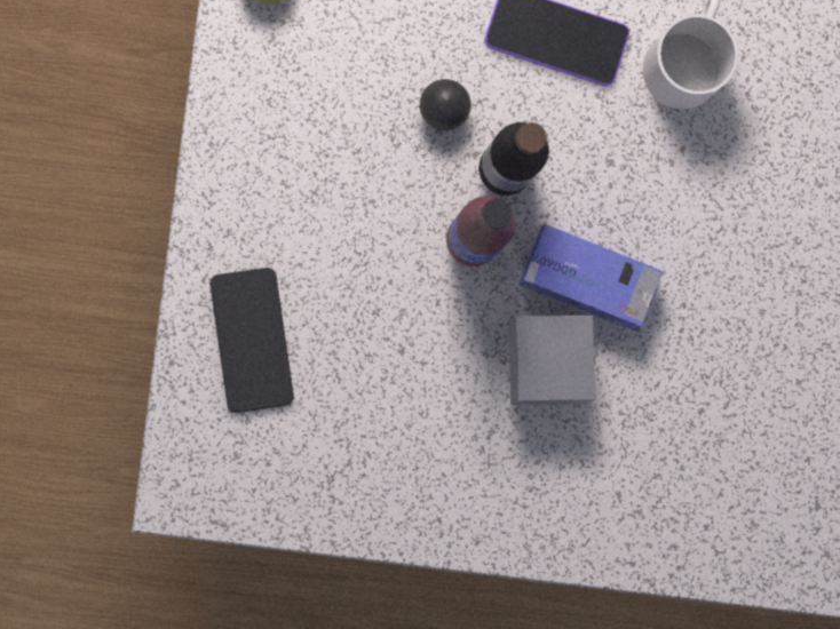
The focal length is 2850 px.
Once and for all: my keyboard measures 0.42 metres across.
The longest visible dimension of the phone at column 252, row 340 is 0.15 metres.
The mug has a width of 0.11 metres.
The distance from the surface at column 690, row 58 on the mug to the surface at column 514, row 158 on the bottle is 0.31 metres.
